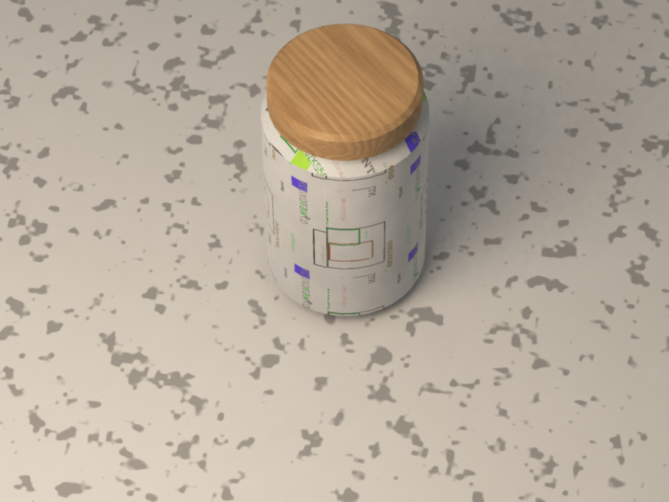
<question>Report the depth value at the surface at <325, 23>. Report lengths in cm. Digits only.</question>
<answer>117.6</answer>
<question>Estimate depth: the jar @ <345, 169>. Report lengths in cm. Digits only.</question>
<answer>99.6</answer>
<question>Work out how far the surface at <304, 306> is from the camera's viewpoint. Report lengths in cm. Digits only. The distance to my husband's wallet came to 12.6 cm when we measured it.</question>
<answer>107.9</answer>
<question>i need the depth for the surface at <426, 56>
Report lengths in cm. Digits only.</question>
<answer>116.3</answer>
